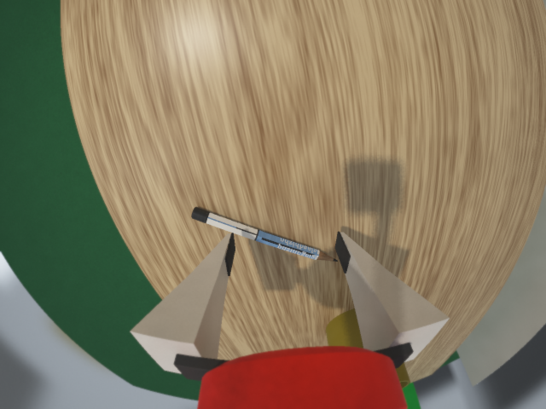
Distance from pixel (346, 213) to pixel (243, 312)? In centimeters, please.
about 16.6 centimetres
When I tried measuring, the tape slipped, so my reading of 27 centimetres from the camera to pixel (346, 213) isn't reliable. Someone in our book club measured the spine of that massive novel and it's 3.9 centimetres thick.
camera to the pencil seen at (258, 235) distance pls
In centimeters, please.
about 17.7 centimetres
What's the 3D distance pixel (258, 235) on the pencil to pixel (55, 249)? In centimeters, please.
about 226.4 centimetres
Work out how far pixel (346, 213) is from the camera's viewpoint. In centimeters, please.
about 17.7 centimetres
